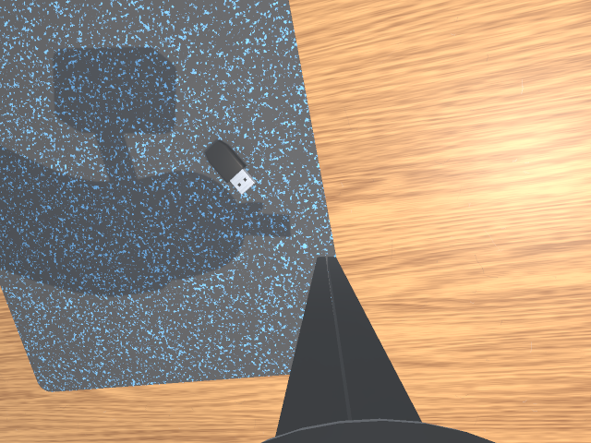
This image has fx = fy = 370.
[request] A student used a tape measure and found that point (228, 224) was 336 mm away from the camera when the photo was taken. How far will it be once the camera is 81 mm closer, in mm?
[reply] 255
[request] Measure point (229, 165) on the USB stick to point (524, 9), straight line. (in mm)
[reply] 247
